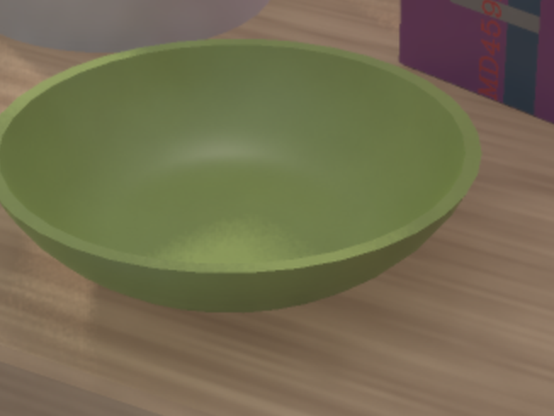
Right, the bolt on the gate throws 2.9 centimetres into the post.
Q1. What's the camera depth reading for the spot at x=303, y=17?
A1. 50.9 centimetres or so.

